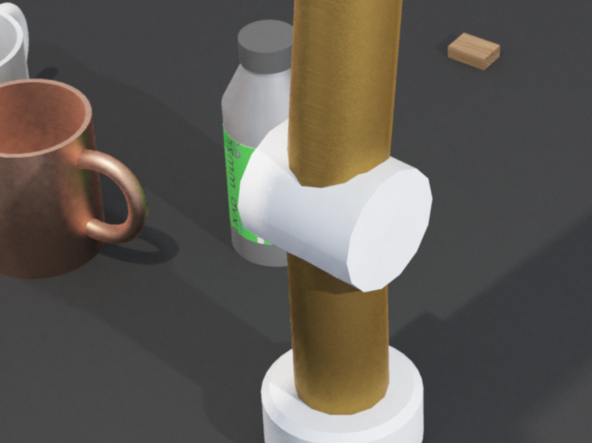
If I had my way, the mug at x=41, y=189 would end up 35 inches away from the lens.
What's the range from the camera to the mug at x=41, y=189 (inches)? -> 45 inches
